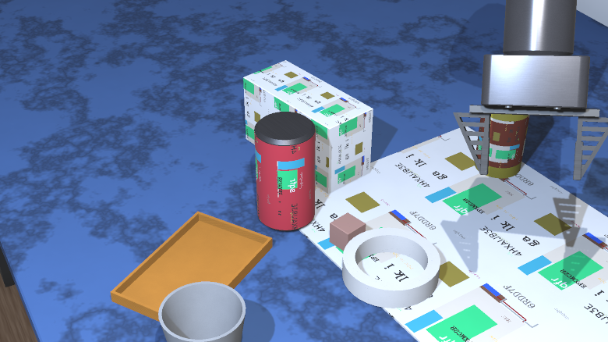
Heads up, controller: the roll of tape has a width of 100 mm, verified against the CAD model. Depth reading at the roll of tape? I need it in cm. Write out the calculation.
True size = 10.0 cm, as given
Edges: (342, 268), (439, 268)
Size in pixels = 439 - 342 = 97 px
Focal length ≈ 900 px
Distance from the camera = focal length * true size / size in pixels = 900 * 10.0 / 97 = 92.8 cm
